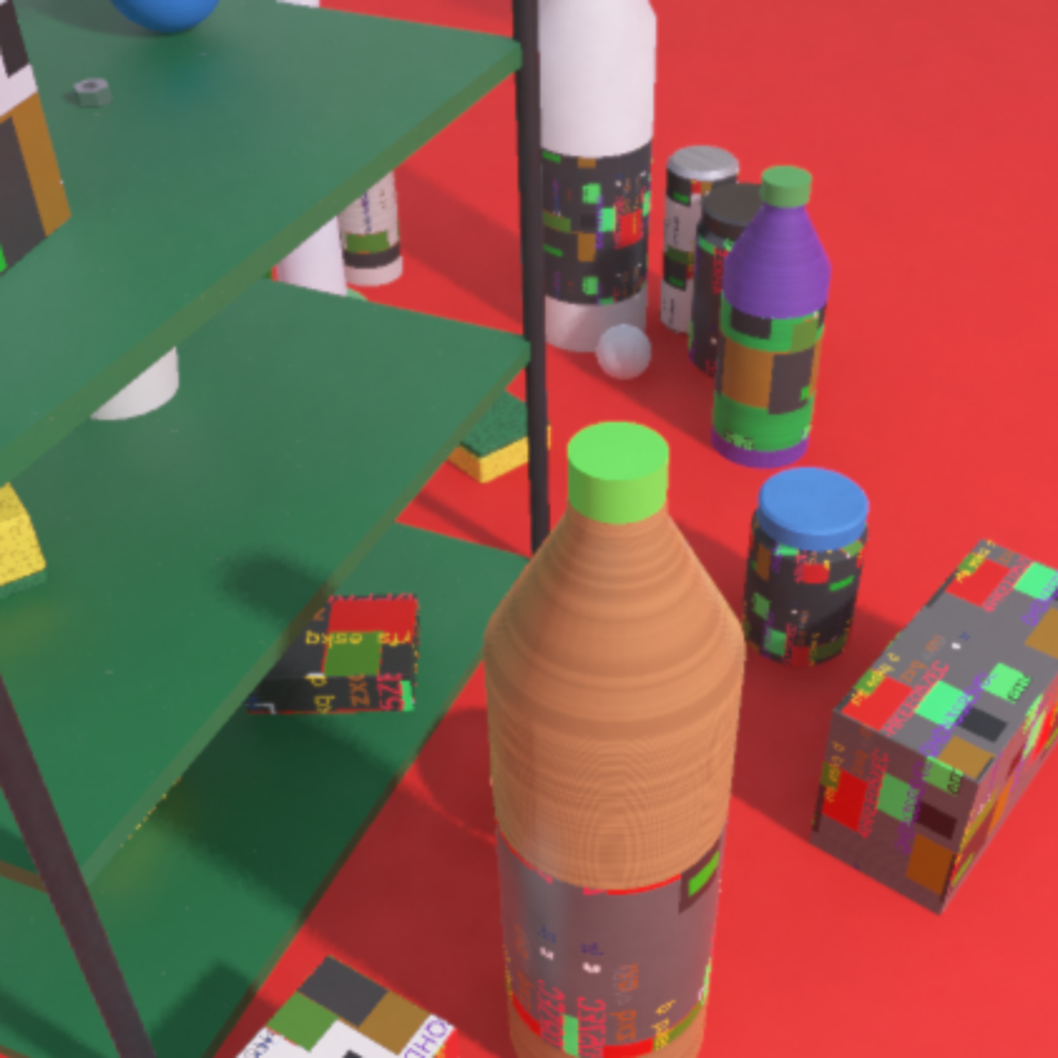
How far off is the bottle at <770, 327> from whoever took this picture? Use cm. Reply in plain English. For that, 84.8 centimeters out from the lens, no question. That's given as 84.8 centimeters.
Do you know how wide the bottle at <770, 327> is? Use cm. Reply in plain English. 6.4 centimeters
